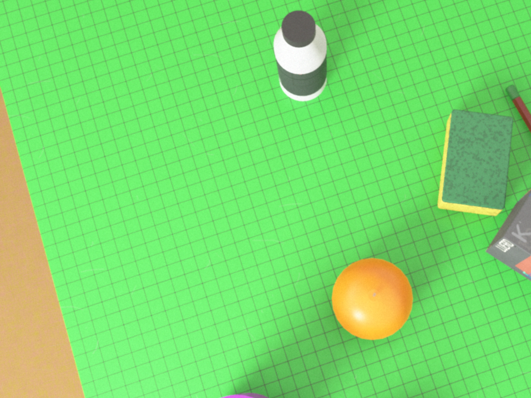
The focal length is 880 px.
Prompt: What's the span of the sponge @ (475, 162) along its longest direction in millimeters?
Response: 97 millimetres.

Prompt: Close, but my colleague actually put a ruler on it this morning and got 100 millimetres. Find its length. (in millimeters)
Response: 100 millimetres.

